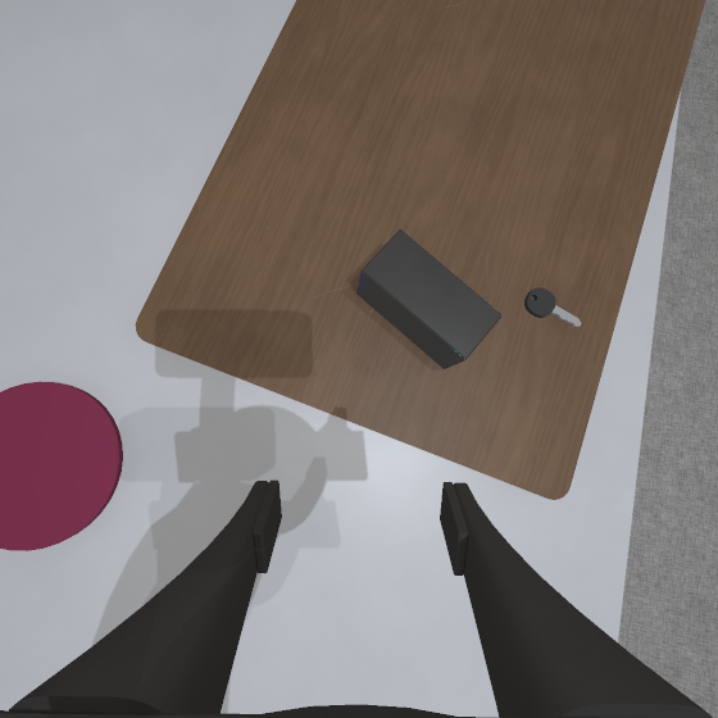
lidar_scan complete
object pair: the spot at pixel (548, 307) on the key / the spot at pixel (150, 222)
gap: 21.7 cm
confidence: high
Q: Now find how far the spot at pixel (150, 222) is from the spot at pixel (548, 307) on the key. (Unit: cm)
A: 21.7
